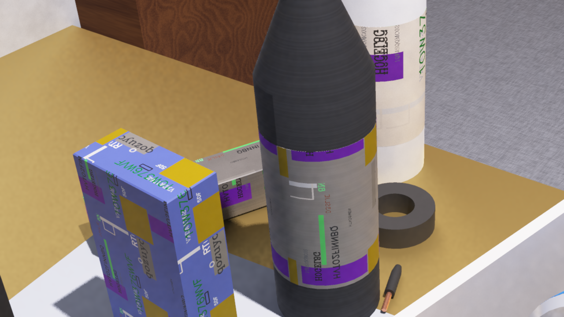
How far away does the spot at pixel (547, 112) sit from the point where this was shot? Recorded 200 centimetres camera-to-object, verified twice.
200 centimetres
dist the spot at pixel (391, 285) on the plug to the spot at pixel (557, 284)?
18.2 centimetres
